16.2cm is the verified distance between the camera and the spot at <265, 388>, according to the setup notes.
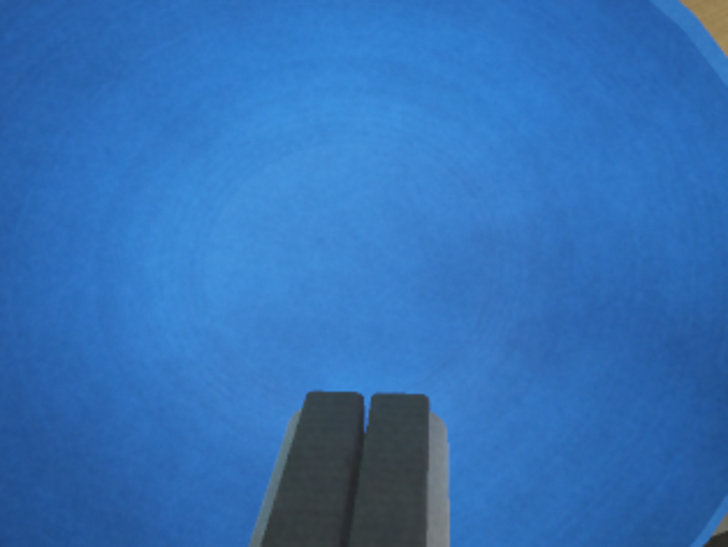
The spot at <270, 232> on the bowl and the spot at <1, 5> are 7.6cm apart.
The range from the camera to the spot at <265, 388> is 16.2cm.
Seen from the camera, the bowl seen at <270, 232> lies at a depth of 14.2cm.
